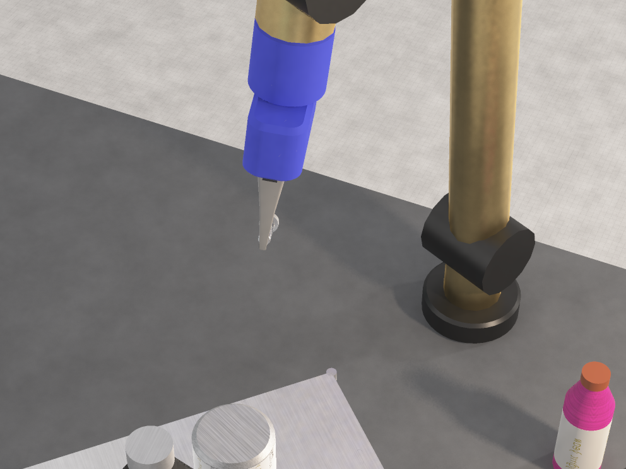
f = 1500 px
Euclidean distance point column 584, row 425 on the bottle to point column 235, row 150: 68 cm
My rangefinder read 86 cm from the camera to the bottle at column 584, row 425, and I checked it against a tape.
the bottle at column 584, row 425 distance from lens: 86 cm
